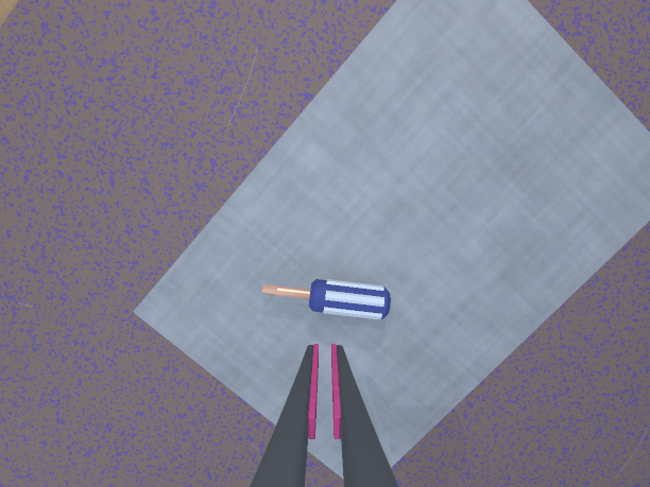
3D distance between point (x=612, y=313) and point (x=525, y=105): 6.4 in.
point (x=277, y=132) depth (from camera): 8.1 in.
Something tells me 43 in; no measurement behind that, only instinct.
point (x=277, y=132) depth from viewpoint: 8.1 in.
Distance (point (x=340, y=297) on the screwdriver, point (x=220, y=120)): 5.5 in.
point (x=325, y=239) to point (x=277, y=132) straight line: 3.1 in.
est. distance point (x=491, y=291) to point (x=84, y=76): 12.1 in.
